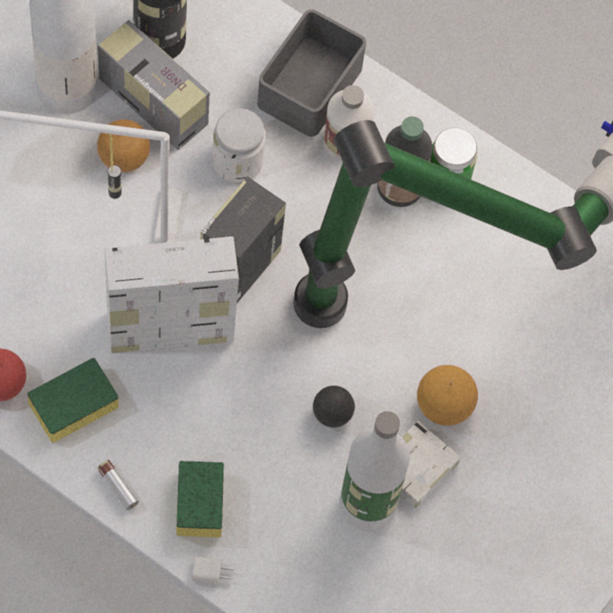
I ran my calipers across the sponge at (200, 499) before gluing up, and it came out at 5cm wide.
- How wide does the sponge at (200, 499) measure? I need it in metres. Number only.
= 0.05
